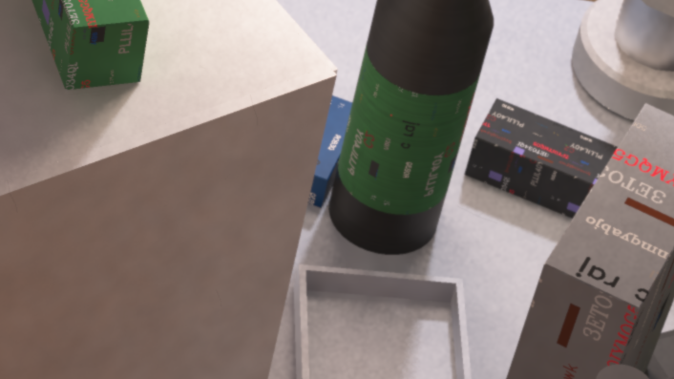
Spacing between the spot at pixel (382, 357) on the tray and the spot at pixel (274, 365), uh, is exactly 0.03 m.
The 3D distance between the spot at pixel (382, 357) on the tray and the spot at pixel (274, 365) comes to 0.03 m.
